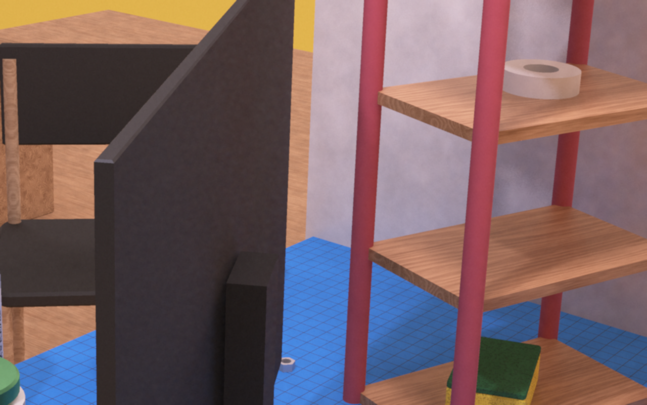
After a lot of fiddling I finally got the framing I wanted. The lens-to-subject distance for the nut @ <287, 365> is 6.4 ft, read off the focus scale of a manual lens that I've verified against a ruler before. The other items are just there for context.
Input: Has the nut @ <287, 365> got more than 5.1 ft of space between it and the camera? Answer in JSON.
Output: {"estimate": true}
